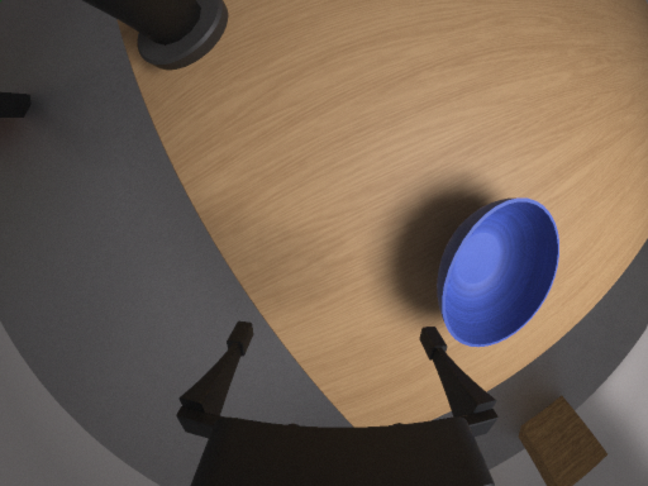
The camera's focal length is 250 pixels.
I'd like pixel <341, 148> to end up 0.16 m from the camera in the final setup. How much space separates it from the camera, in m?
around 0.2 m
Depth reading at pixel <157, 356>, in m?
around 1.18 m
